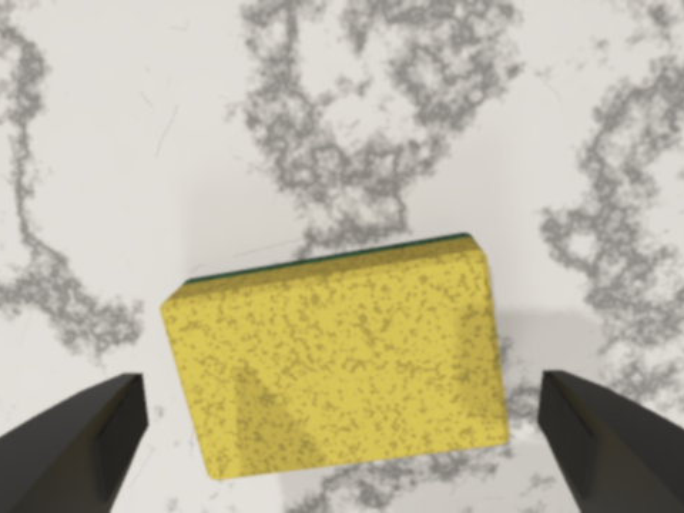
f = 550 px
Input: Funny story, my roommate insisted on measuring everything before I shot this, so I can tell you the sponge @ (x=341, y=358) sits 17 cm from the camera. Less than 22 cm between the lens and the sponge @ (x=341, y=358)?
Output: yes
